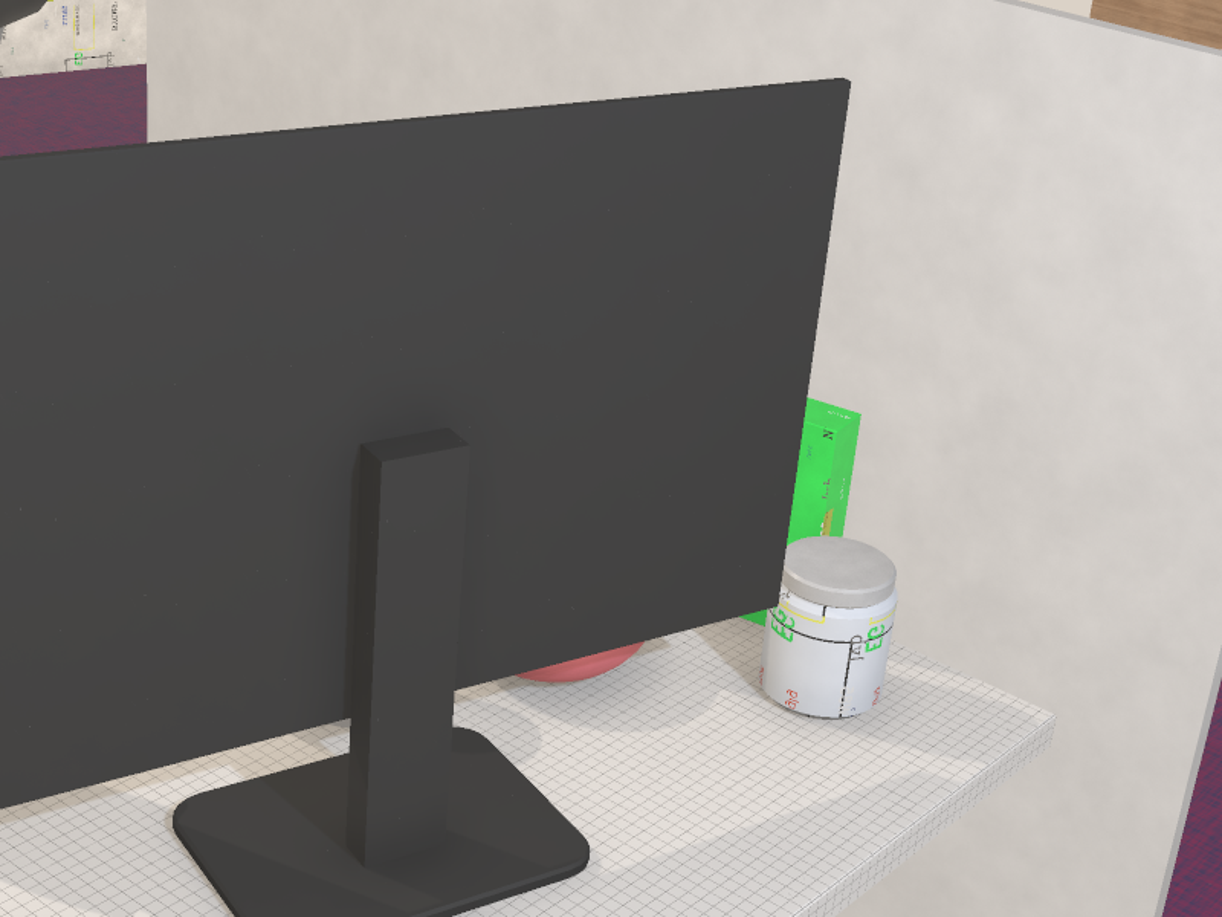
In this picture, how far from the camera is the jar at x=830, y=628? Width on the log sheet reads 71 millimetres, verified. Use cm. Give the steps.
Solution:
True size: about 7.1 cm (as stated)
Opposite edges: (767, 617), (889, 638)
Size in pixels = sqrt((889 - 767)^2 + (638 - 617)^2) = 124 px
Focal length: about 2060 px
Distance from the camera = focal length * true size / size in pixels = 2060 * 7.1 / 124 = 118.0 cm
